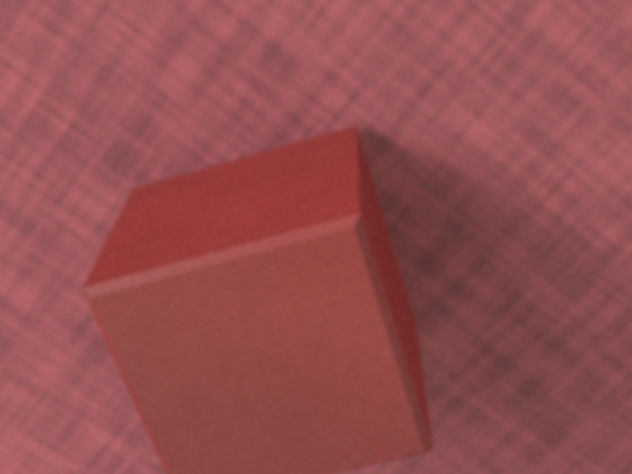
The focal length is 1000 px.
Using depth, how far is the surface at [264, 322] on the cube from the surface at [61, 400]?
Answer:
7.5 centimetres
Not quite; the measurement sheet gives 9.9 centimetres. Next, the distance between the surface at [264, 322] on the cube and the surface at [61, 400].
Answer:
9.9 centimetres
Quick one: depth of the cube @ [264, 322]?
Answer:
19.2 centimetres
